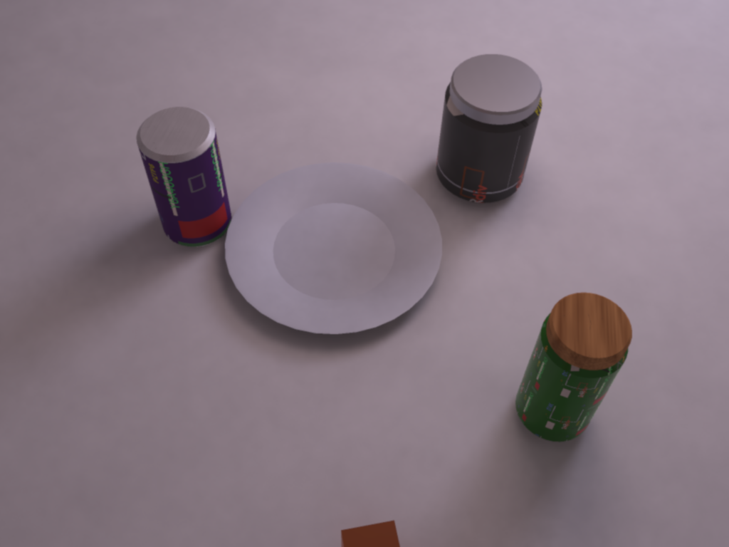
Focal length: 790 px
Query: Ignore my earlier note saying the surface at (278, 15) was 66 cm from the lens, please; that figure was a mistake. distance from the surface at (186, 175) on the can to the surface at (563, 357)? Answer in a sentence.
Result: The segment joining the surface at (186, 175) on the can and the surface at (563, 357) has a length of 34.1 cm.
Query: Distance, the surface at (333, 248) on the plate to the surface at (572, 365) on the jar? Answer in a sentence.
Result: Measured in 3D, the distance from the surface at (333, 248) on the plate to the surface at (572, 365) on the jar is 27.7 cm.
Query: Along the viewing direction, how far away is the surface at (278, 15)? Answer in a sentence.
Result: In camera coordinates, the surface at (278, 15) has a depth of 95.3 cm.
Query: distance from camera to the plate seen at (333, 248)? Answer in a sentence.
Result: Relative to the camera, the plate seen at (333, 248) sits at a depth of 74.1 cm.
